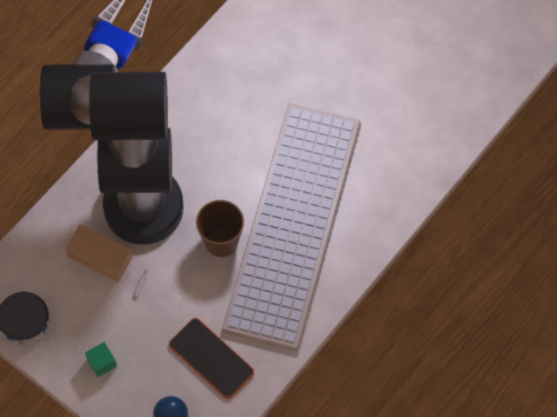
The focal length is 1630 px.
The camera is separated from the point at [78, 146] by 3.71 m.
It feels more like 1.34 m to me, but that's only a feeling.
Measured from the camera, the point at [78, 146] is 3.71 m away.
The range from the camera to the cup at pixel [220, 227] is 2.78 m.
